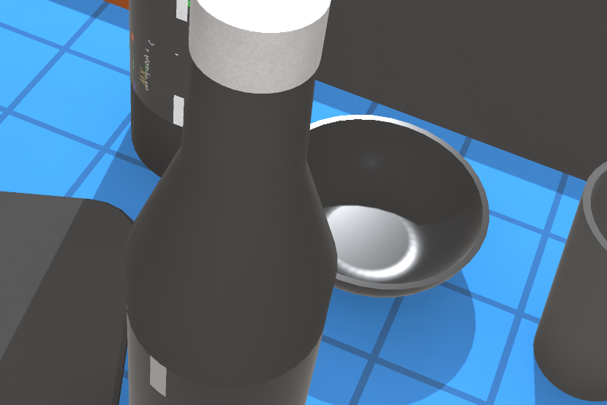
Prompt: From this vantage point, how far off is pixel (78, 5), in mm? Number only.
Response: 561

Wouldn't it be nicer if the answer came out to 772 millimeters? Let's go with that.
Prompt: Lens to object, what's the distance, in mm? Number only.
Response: 561

